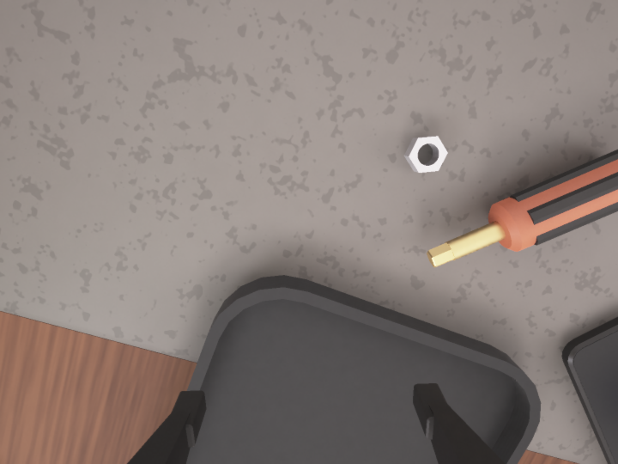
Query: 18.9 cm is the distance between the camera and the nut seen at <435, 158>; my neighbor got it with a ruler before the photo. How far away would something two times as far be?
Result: 37.8 cm
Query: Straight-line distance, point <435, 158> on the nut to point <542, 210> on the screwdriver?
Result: about 5.2 cm
